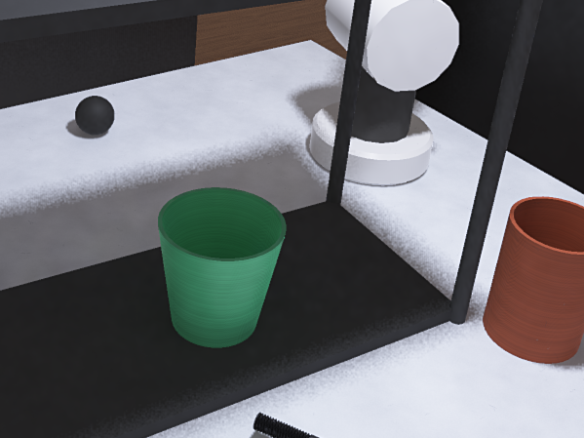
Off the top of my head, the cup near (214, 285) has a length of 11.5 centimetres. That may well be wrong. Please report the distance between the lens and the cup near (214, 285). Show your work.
Real size ≈ 11.3 cm
Edges: (185, 338), (233, 189)
Apparent size = sqrt((233 - 185)^2 + (338 - 189)^2) = 157 px
Focal length ≈ 920 px
Depth = focal length * real size / apparent size = 920 * 11.3 / 157 = 66.2 cm
